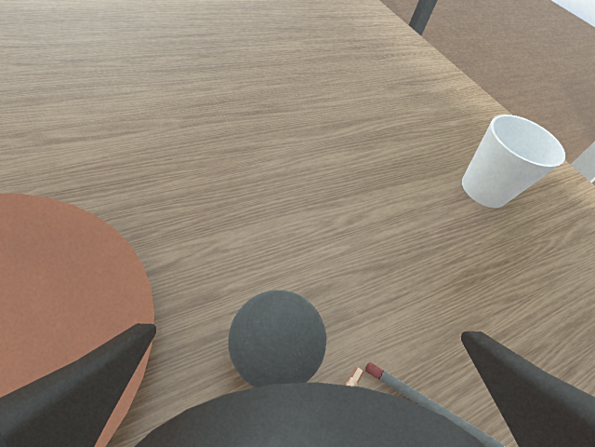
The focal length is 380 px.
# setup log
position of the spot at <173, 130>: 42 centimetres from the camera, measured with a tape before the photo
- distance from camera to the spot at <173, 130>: 42 centimetres
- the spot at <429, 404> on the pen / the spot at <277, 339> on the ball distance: 14 centimetres
